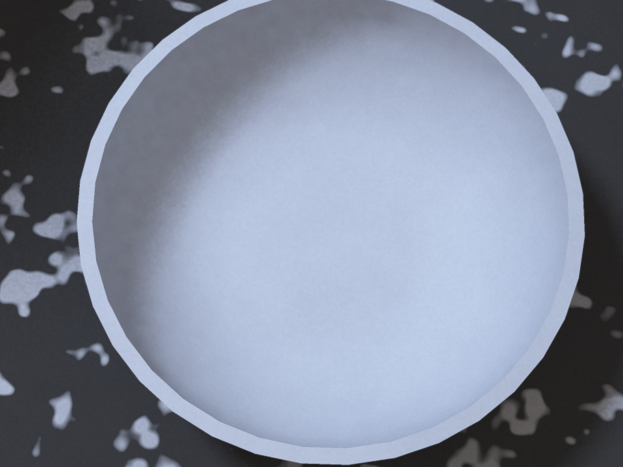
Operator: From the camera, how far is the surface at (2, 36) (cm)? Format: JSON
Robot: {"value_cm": 27.2}
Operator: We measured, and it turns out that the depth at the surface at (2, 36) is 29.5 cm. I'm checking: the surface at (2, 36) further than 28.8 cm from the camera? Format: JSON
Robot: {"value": true}
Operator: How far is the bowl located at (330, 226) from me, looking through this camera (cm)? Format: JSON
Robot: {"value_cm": 27.7}
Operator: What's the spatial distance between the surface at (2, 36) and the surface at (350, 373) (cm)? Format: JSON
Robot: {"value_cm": 12.3}
